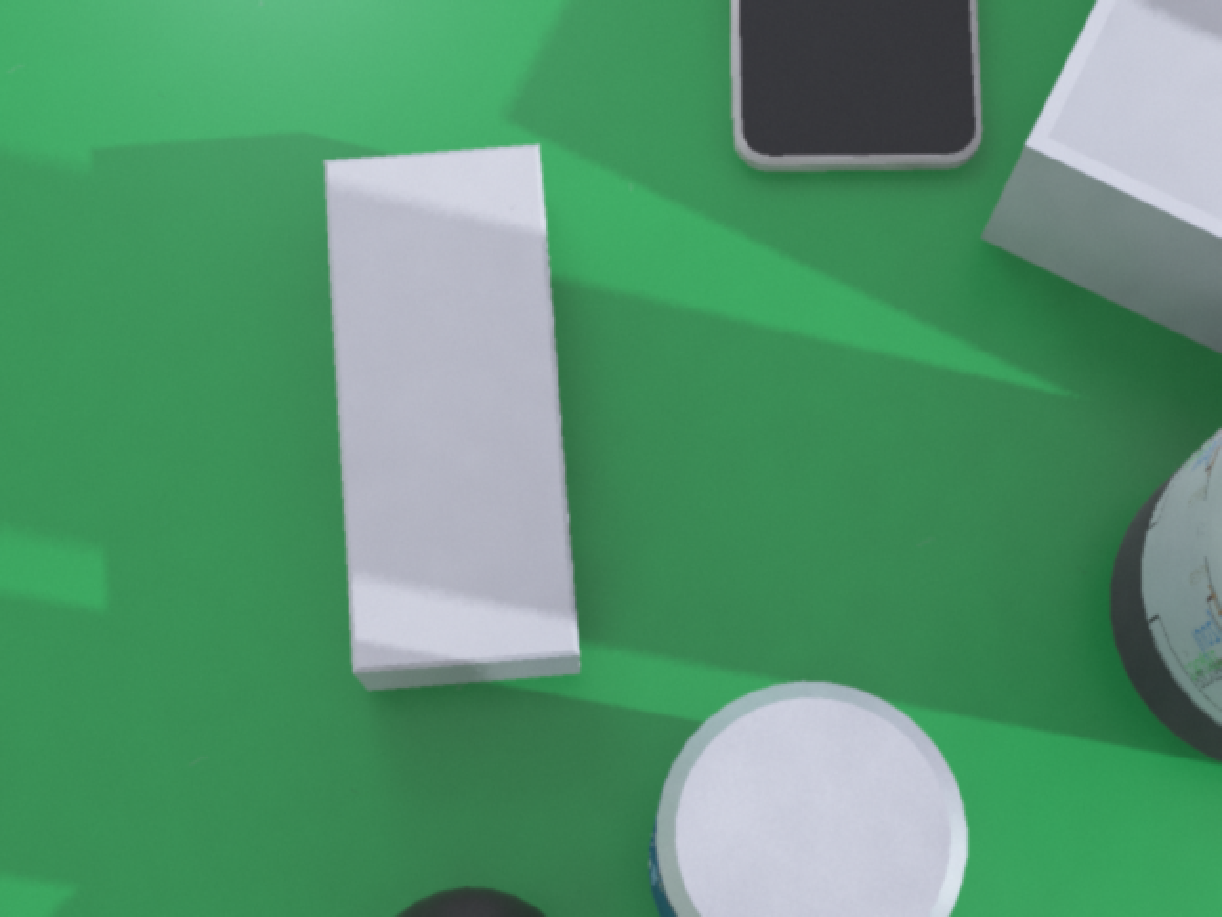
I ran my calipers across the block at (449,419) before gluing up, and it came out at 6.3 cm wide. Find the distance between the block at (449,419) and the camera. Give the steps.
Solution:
True span ≈ 6.3 cm (from the question)
Endpoints: (340, 426), (561, 409)
Span in pixels = √((561 − 340)² + (426 − 409)²) = 222 px
Focal length ≈ 2420 px
Distance = focal length × true span / span in pixels = 2420 × 6.3 / 222 = 68.7 cm
